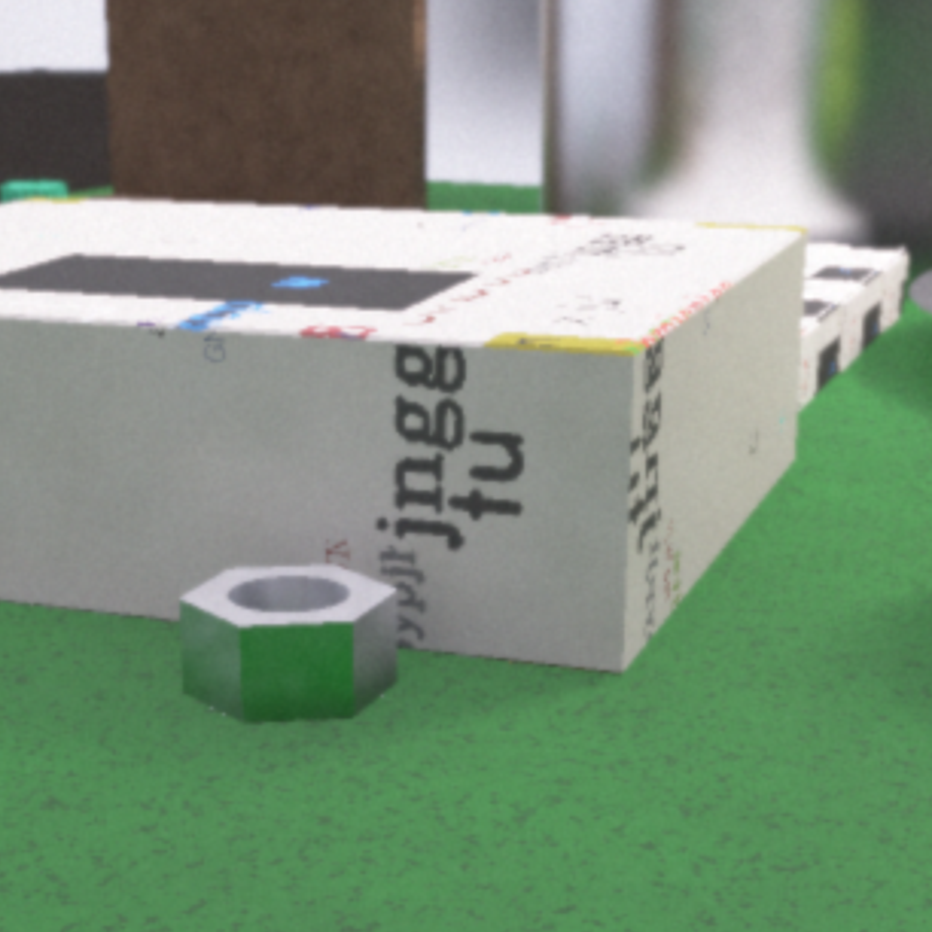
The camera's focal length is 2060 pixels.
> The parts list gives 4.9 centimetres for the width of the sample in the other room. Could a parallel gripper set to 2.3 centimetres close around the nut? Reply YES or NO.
NO
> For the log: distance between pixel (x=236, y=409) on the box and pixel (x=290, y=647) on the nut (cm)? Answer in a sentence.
The direct distance between pixel (x=236, y=409) on the box and pixel (x=290, y=647) on the nut works out to 5.6 centimetres.
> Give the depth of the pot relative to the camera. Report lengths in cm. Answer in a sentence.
The z-distance from the camera to the pot is 69.4 centimetres.
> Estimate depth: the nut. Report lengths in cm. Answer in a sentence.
Seen from the camera, the nut lies at a depth of 33.3 centimetres.
